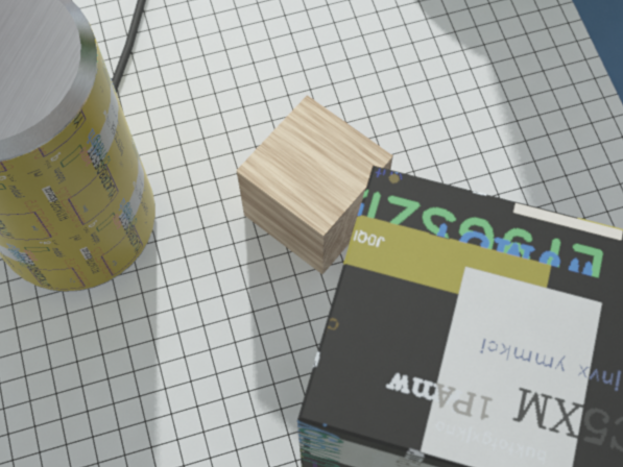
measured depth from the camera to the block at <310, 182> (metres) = 0.355
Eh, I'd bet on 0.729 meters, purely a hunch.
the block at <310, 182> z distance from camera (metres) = 0.355
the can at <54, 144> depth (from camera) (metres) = 0.281
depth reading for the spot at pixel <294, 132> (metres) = 0.363
